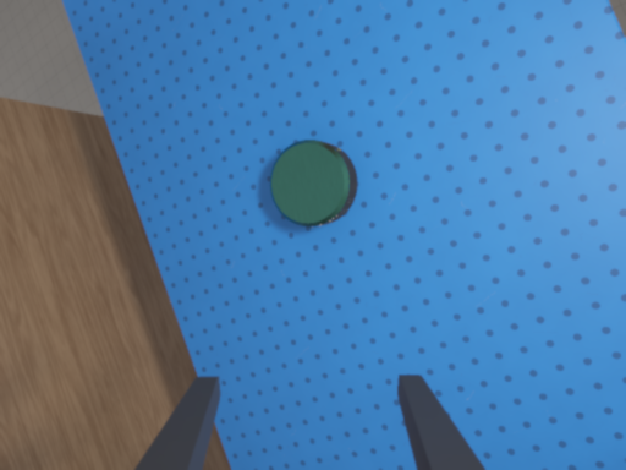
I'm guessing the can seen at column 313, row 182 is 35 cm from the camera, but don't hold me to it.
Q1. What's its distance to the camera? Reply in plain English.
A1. Roughly 41.8 cm from the viewpoint.

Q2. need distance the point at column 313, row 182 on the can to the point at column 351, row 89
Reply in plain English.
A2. roughly 10.2 cm

